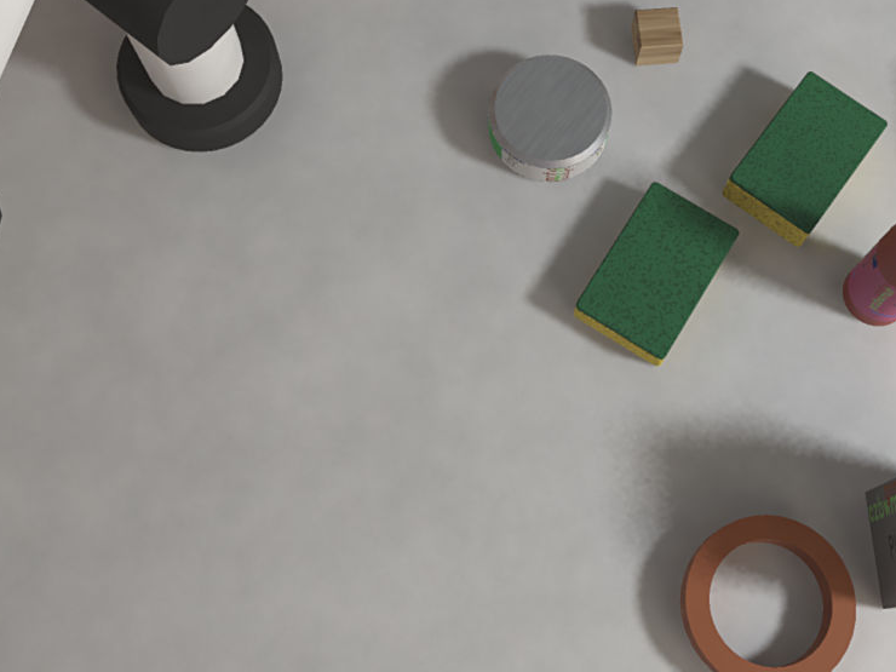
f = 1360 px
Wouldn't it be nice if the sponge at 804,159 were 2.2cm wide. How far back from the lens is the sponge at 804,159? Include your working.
Physical size ≈ 6.5 cm
Edges: (764, 129), (843, 186)
Size in the image = √((843 - 764)² + (186 - 129)²) = 97 px
Depth = focal length · physical size / size in the image = 1360 · 6.5 / 97 = 91.1 cm
